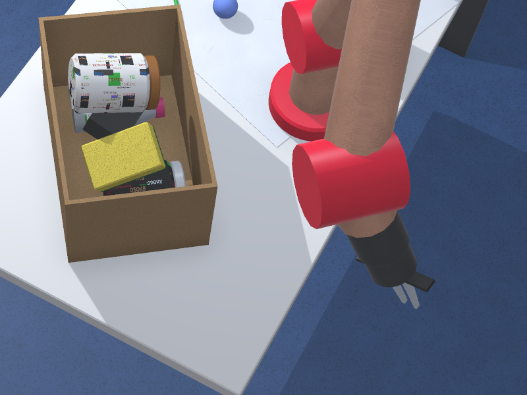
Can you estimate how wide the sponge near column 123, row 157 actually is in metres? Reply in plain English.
It measures about 0.07 m.
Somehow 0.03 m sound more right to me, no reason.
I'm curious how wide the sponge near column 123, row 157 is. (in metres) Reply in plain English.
About 0.07 m across.
